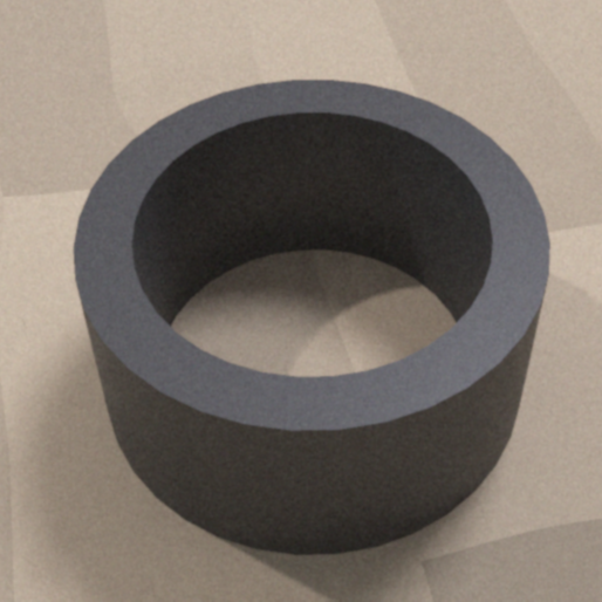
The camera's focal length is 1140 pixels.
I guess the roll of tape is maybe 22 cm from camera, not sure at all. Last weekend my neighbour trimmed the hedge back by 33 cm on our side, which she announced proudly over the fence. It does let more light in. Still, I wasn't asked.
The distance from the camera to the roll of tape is 29 cm.
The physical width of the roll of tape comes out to 10 cm.
